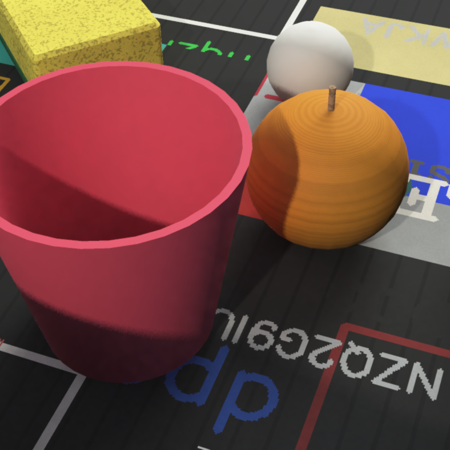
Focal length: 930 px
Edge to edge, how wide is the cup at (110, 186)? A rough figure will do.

The cup at (110, 186) measures 9 cm across.

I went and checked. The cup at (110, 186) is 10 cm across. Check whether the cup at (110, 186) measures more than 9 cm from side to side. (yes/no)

yes

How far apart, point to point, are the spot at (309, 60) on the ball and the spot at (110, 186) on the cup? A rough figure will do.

Straight-line distance, the spot at (309, 60) on the ball to the spot at (110, 186) on the cup: 13 cm.

